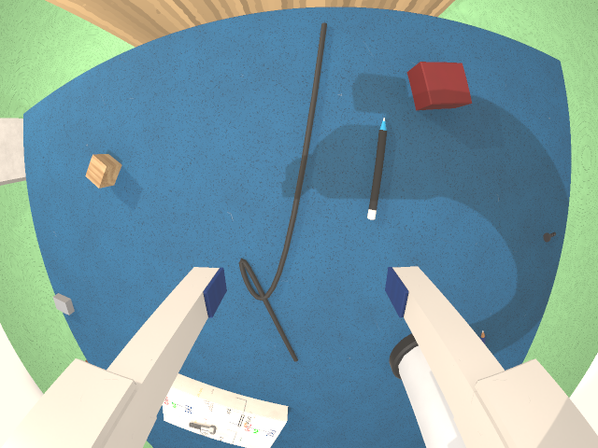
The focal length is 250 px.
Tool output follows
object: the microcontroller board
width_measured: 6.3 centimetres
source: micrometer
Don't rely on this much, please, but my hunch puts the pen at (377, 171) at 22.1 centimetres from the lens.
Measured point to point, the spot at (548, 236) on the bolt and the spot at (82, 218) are 69.5 centimetres apart.
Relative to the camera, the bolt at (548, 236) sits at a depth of 25.5 centimetres.
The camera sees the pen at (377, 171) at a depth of 24.5 centimetres.
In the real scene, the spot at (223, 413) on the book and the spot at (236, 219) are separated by 31.8 centimetres, point to point.
